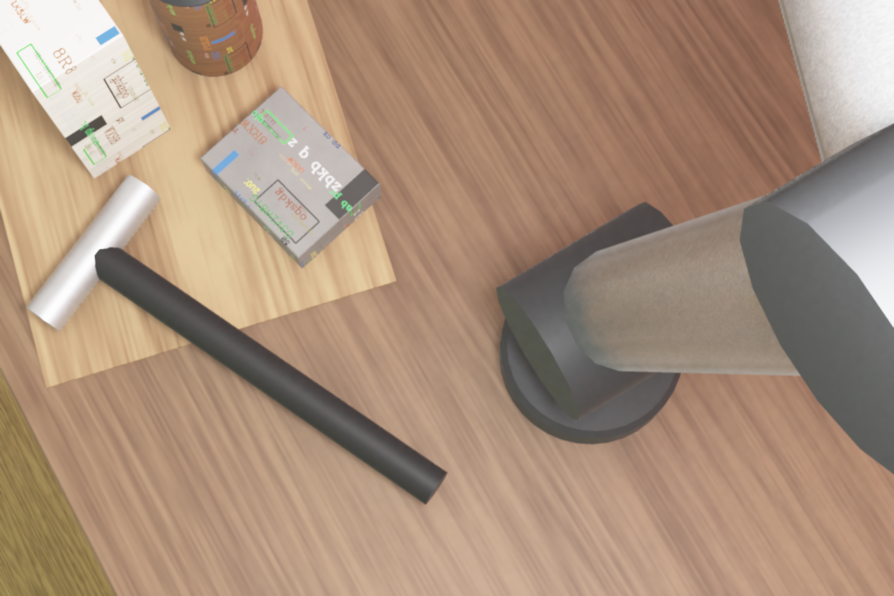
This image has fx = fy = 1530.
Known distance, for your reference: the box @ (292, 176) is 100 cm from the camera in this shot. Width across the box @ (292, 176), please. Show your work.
Distance = 100.0 cm (your figure)
Edges: (239, 122), (344, 230)
Apparent size = sqrt((344 - 239)^2 + (230 - 122)^2) = 151 px
Physical size = distance * apparent size / focal length = 100.0 * 151 / 1530 = 9.9 cm
